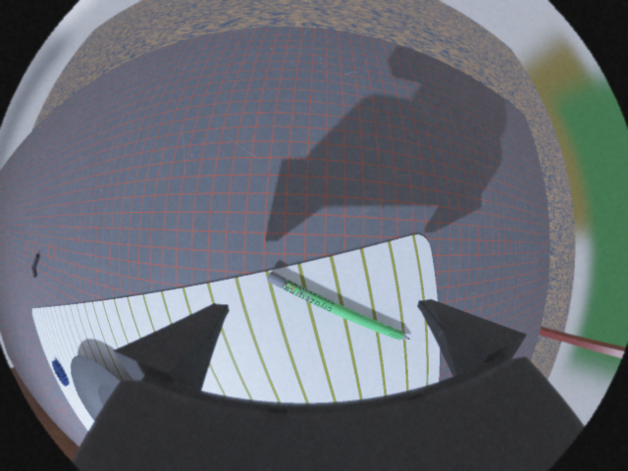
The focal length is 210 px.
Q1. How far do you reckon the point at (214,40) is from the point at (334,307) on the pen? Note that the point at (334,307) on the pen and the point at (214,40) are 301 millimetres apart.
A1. 301 millimetres

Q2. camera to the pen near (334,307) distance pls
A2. about 130 millimetres

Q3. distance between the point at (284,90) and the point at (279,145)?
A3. about 57 millimetres

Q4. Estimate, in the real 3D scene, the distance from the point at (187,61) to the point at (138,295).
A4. about 241 millimetres

